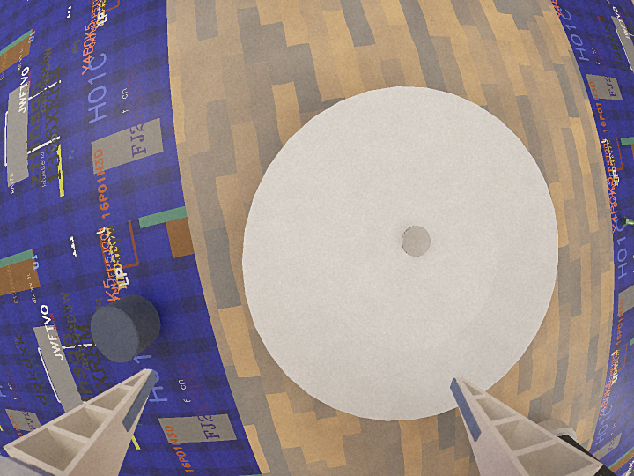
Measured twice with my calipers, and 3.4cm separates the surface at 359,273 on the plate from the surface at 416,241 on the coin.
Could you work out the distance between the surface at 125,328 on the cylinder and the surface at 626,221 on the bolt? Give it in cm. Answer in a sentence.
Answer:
It comes to 34.2 cm.
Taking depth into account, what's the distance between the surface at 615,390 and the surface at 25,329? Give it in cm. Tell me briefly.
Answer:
49.5 cm
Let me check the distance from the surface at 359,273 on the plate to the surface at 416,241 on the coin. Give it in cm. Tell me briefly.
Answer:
3.4 cm, going by the figure you gave.
